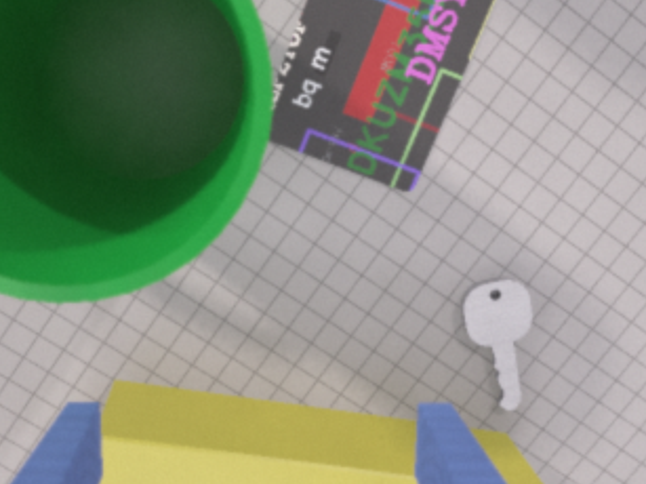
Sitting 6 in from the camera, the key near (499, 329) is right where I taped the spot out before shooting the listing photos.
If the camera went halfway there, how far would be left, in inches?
3 in
